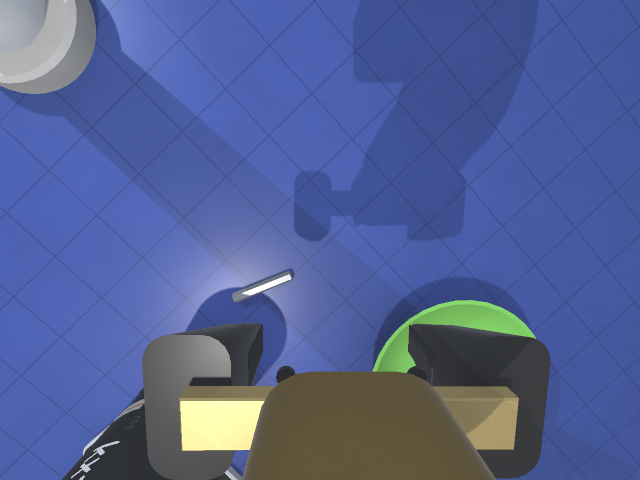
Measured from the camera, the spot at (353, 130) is 0.213 metres away.
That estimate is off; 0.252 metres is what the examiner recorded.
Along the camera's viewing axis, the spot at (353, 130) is 0.252 metres out.
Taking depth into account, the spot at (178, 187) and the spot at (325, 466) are 0.248 metres apart.
